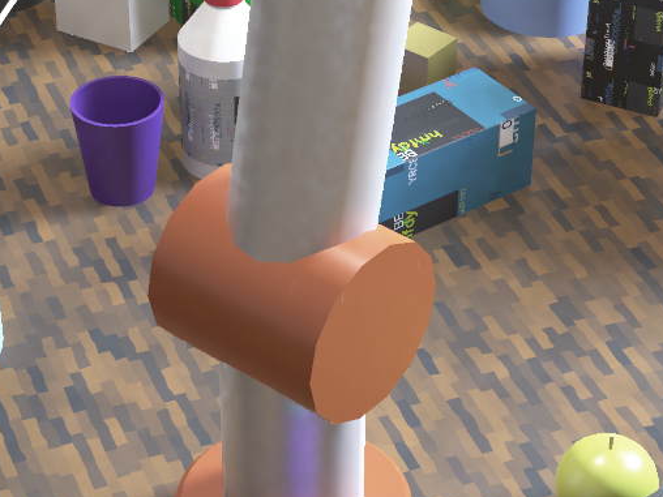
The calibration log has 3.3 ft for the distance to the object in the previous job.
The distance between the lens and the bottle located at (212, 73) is 5.1 ft.
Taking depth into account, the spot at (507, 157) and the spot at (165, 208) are 0.8 ft apart.
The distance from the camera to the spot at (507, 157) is 5.2 ft.
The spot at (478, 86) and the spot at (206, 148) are 0.7 ft apart.
